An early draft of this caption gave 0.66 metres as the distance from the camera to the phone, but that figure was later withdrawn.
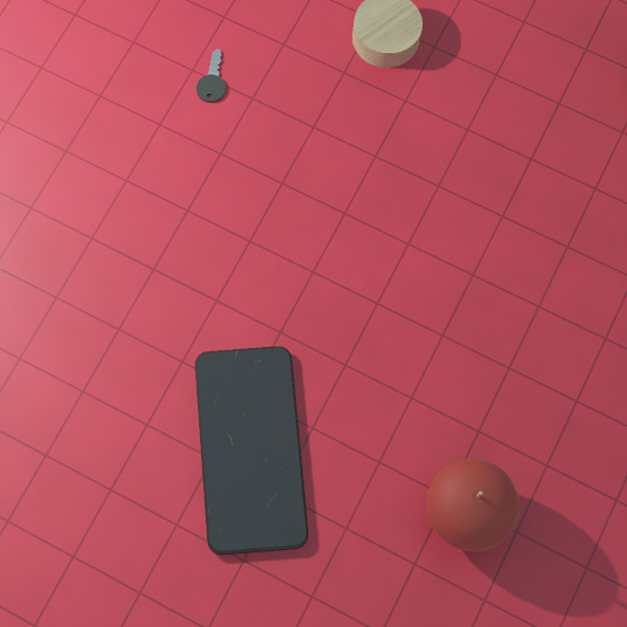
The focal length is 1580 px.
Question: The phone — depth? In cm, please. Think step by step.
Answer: True size ≈ 14.5 cm
Opposite edges: (243, 349), (258, 551)
Size in the image = √((258 - 243)² + (551 - 349)²) = 203 px
Depth = focal length · true size / size in the image = 1580 · 14.5 / 203 = 112.9 cm
